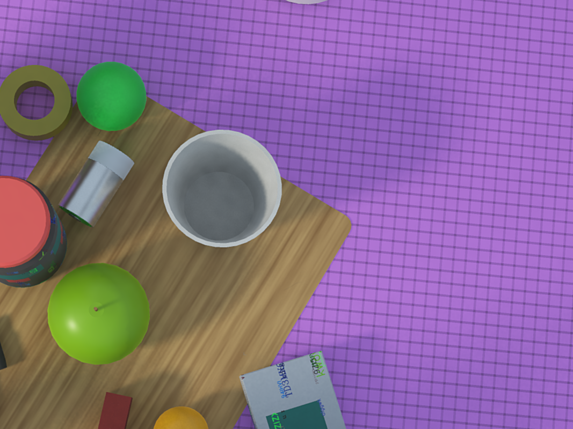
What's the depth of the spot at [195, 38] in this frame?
Around 1128 mm
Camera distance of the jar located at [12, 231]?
Around 961 mm
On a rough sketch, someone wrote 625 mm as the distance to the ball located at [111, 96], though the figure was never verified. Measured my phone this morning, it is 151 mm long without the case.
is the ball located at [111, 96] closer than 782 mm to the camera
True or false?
False
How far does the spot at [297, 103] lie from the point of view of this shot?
Around 1126 mm
